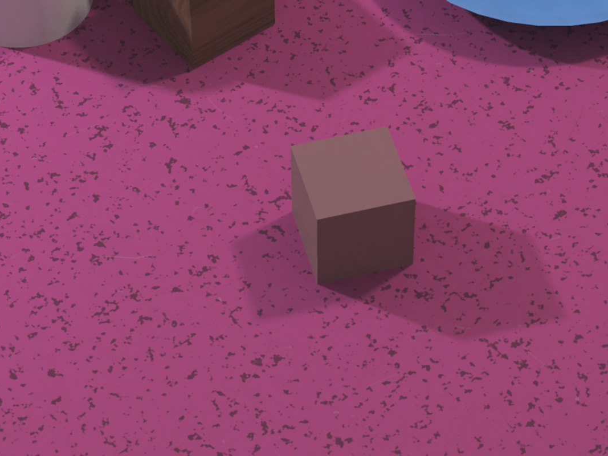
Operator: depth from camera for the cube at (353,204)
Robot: roughly 112.7 cm
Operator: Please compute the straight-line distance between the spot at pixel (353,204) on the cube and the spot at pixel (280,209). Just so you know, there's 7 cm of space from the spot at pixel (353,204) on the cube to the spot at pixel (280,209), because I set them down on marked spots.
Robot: 7 cm
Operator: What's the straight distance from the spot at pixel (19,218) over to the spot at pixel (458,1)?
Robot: roughly 25.2 cm
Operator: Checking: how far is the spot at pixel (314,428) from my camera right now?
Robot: roughly 111 cm
